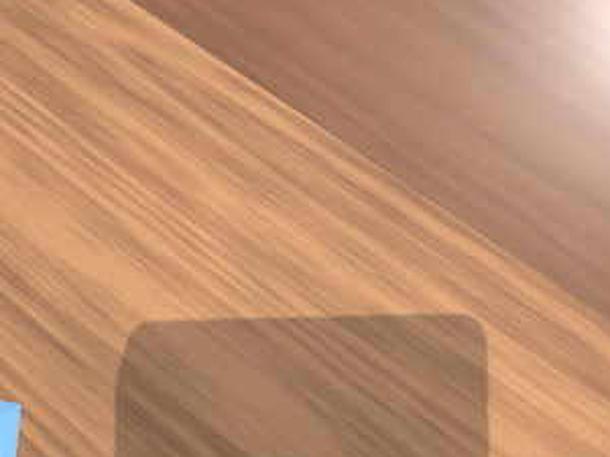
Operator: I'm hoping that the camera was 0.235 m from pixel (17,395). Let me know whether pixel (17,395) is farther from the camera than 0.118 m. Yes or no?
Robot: Yes.
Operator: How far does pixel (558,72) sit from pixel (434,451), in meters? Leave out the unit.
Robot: 0.081
